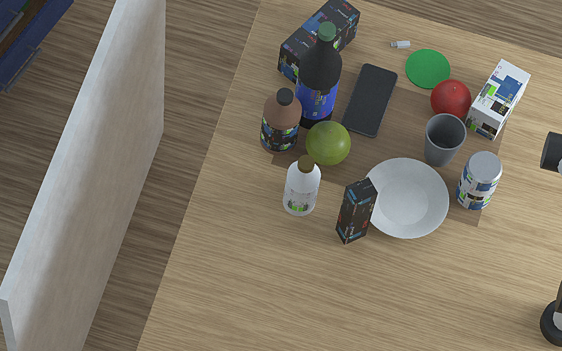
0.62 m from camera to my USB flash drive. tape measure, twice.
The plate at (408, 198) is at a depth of 3.05 m.
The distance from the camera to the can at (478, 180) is 2.95 m.
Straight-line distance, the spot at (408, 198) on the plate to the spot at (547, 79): 0.38 m.
